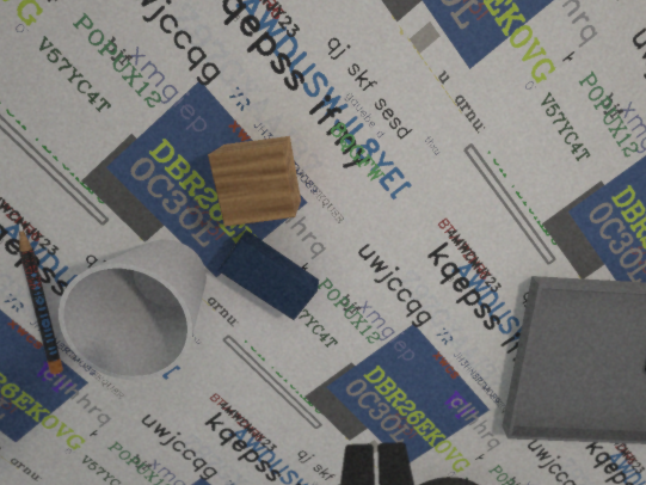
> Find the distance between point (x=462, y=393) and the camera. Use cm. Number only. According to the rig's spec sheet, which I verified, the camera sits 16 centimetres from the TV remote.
42
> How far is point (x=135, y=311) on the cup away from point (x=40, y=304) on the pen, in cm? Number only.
7.5
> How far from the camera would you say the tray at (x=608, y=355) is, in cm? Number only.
40
